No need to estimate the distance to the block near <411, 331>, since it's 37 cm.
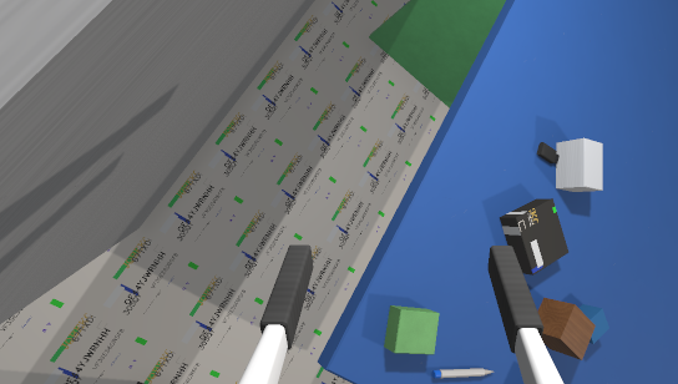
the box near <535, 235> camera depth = 42.6 cm
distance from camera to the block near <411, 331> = 37 cm
